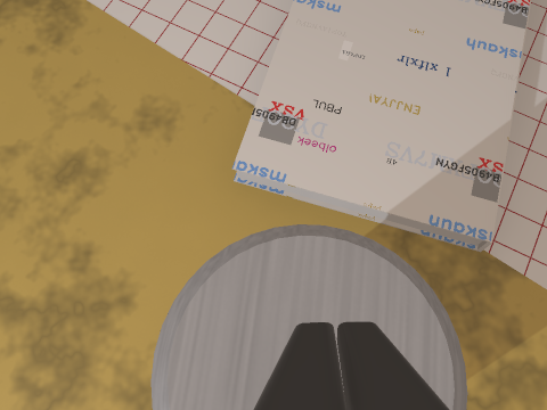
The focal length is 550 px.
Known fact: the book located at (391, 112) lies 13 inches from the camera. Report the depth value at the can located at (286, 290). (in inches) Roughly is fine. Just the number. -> 6
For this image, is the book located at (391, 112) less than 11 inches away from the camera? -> no
